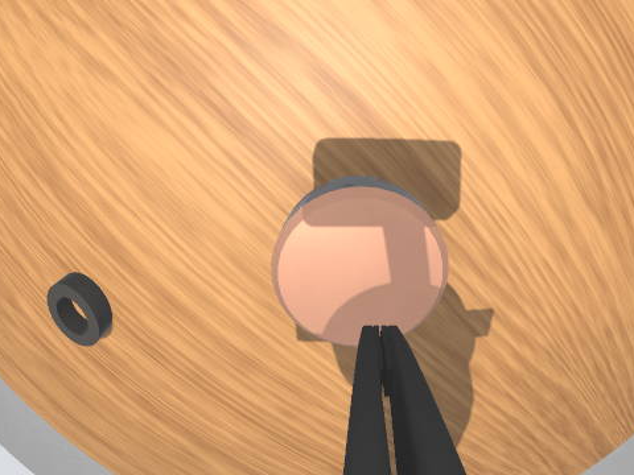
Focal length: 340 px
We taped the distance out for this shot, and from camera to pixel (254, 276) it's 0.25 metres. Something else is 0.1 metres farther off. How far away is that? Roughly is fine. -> 0.35 metres.
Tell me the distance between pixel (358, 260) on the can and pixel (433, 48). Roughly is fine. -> 0.14 metres.
